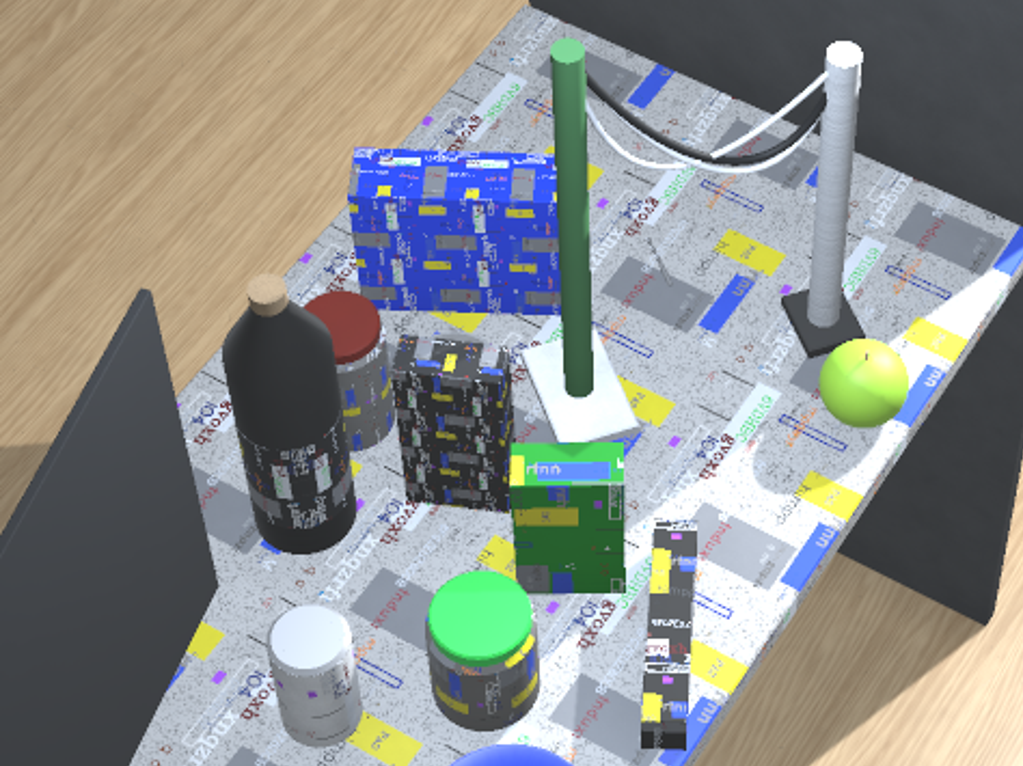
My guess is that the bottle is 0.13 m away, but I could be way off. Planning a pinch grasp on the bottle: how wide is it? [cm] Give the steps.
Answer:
Depth: about 220.9 cm
Edges: (235, 424), (339, 403)
Size in the image = sqrt((339 - 235)^2 + (424 - 403)^2) = 106 px
Focal length: about 2740 px
Physical size = depth * size in the image / focal length = 220.9 * 106 / 2740 = 8.5 cm
